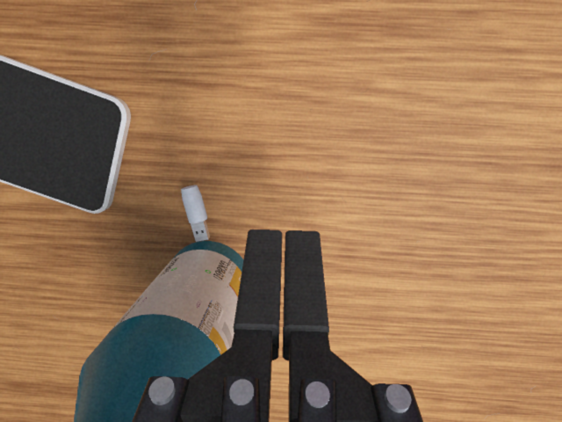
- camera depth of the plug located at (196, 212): 20 cm.
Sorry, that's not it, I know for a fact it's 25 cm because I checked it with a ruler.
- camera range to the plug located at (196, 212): 25 cm.
